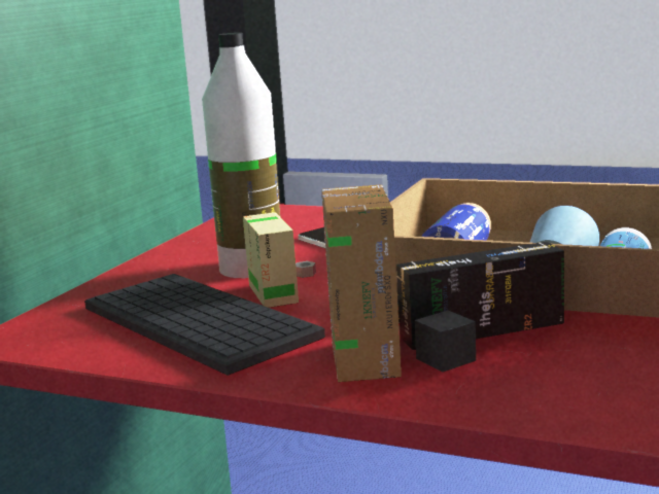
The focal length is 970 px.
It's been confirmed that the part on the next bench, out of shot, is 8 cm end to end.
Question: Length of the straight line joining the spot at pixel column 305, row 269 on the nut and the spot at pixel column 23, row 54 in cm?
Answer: About 47.9 cm apart.

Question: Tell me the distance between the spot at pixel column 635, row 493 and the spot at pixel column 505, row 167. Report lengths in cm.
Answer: Around 358.9 cm, point to point.

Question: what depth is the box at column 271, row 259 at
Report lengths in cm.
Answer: That's 114.4 cm.

